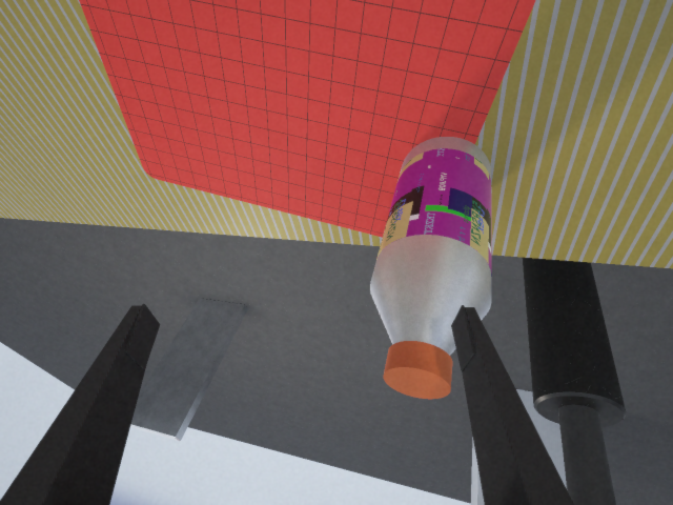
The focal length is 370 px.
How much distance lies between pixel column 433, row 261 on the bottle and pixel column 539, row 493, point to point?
10.4 centimetres
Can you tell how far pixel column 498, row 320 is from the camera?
146.6 centimetres
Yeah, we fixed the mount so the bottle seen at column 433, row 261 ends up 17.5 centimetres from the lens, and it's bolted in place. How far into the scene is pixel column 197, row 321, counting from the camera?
189.7 centimetres
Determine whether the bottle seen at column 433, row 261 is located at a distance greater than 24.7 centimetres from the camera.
no
